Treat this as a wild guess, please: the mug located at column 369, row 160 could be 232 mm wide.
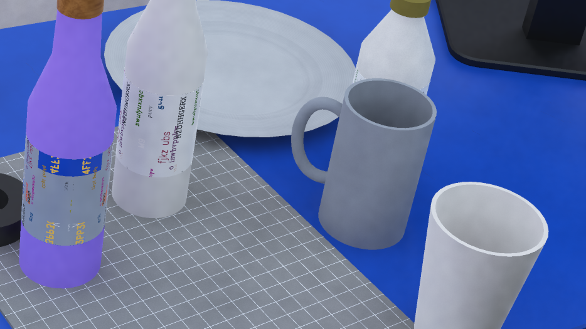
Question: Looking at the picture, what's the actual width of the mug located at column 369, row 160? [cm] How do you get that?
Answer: Depth ≈ 96.5 cm
Edges: (291, 141), (419, 175)
Size in pixels = sqrt((419 - 291)^2 + (175 - 141)^2) = 132 px
Focal length ≈ 1240 px
True size = depth * size in pixels / focal length = 96.5 * 132 / 1240 = 10.3 cm
